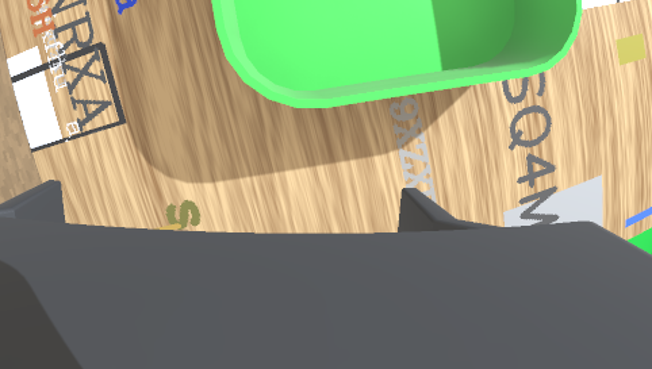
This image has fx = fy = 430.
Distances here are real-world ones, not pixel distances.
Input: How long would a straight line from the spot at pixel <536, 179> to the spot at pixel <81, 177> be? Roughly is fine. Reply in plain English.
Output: Straight-line distance, the spot at pixel <536, 179> to the spot at pixel <81, 177>: 26 cm.
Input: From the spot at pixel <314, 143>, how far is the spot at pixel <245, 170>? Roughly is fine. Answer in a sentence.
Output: In the real scene, the spot at pixel <314, 143> and the spot at pixel <245, 170> are separated by 4 cm, point to point.
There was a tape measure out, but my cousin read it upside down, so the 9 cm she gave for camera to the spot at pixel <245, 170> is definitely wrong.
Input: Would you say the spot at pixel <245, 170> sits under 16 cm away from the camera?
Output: No
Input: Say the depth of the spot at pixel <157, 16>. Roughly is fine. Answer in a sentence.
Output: The distance from the camera to the spot at pixel <157, 16> is 19 cm.
